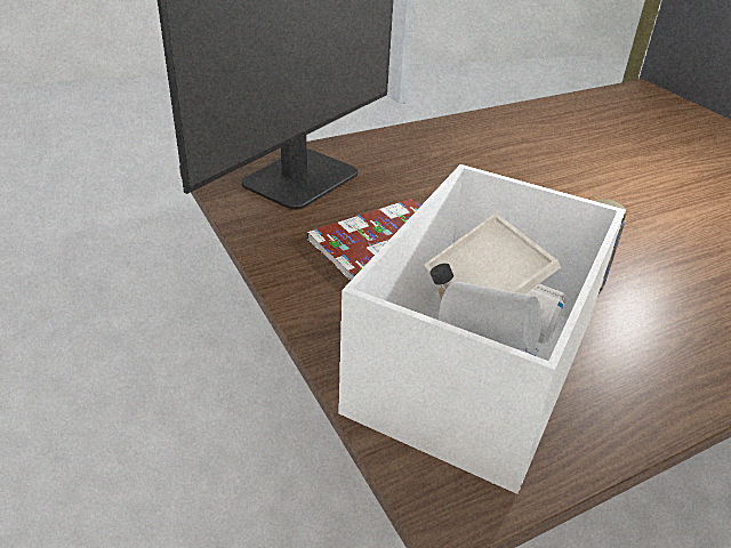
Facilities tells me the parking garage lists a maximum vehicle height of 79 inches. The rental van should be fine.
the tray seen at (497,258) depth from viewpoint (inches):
36.6
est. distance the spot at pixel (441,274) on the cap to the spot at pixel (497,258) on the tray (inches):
3.3
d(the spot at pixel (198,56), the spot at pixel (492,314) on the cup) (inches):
26.3
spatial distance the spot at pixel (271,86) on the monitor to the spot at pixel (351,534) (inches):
41.9
